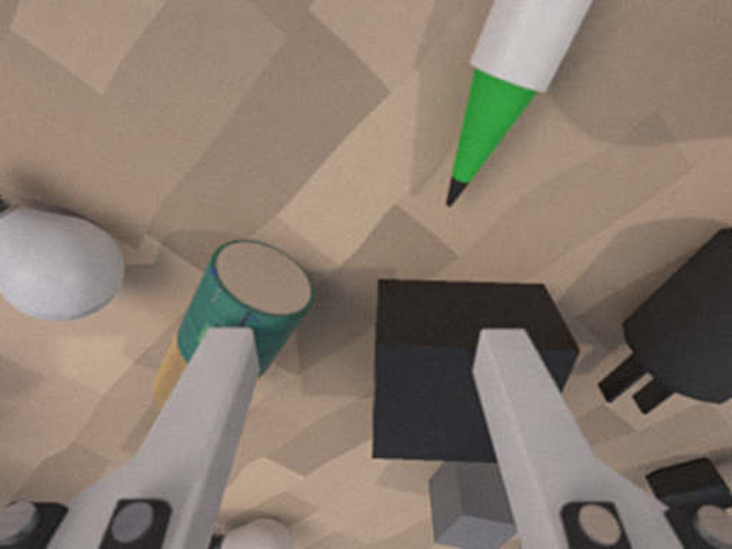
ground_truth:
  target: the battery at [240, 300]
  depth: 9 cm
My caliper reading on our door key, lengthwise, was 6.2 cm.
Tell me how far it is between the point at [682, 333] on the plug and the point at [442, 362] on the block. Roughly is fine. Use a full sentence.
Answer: Taking depth into account, the point at [682, 333] on the plug and the point at [442, 362] on the block are 6 cm apart.
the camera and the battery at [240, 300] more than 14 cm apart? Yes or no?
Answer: no
